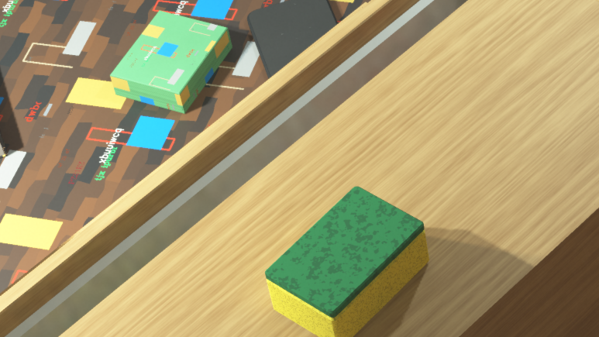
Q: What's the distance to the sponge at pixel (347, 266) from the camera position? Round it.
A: The camera is 1.2 m from the sponge at pixel (347, 266).
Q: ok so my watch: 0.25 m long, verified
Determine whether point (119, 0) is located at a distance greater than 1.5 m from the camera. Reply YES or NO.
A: YES
